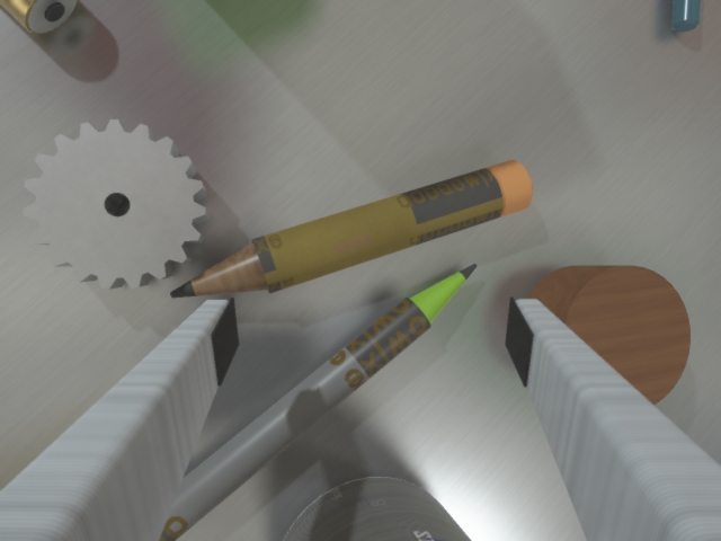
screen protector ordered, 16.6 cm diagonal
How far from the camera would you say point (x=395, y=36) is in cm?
18.5 cm

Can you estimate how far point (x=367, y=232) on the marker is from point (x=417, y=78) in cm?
6.2 cm

